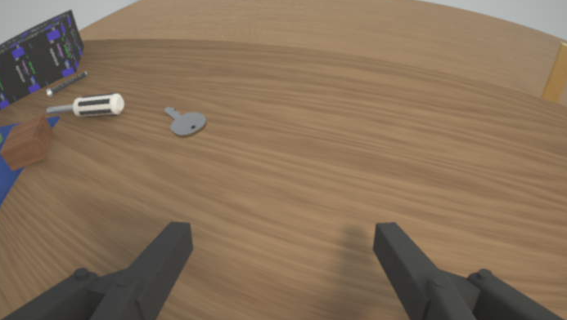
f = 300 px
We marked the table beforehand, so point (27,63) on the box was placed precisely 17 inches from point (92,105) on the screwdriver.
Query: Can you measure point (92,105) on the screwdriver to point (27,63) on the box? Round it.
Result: 17 inches
